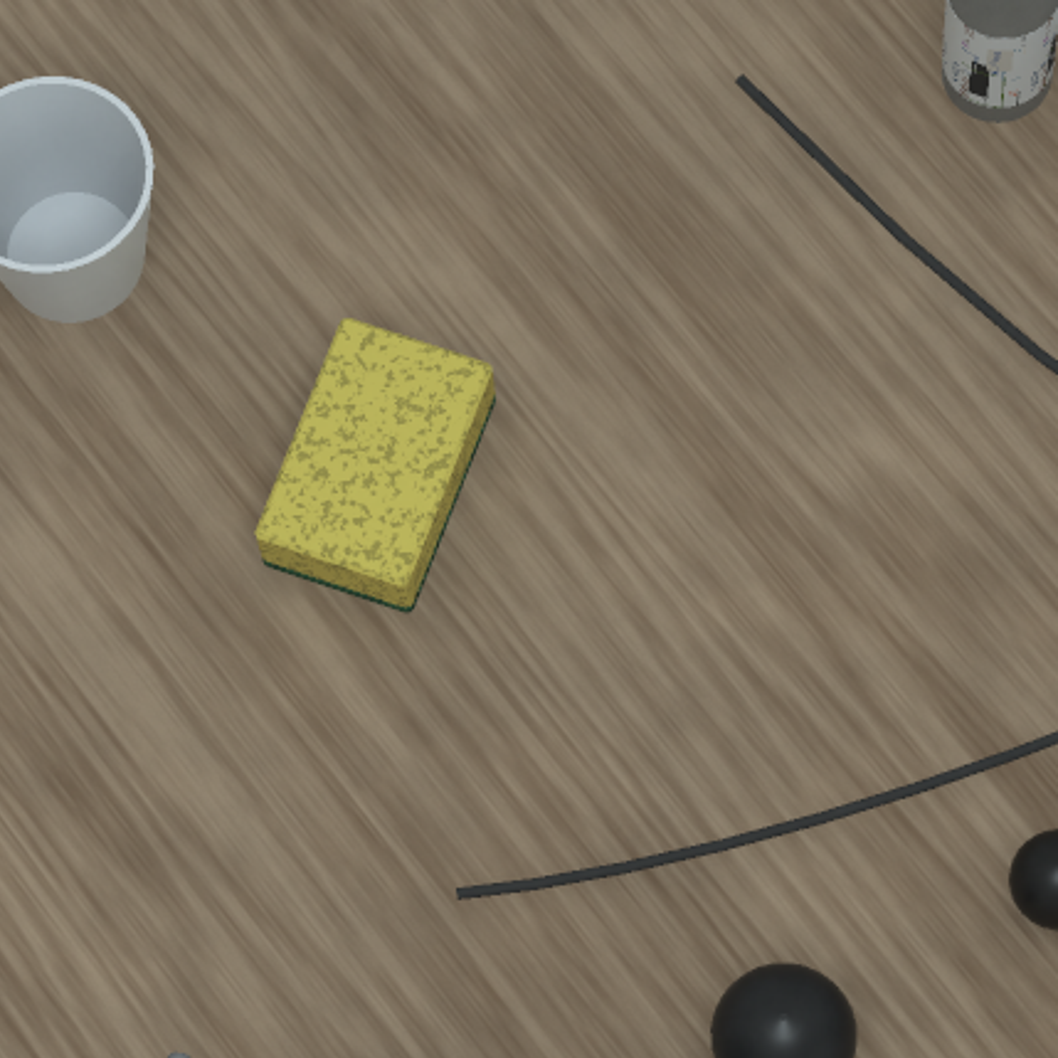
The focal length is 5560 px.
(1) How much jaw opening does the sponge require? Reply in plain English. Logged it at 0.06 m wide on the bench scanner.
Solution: Using the given value, 0.06 m.
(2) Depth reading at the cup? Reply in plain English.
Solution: That's 2 m.
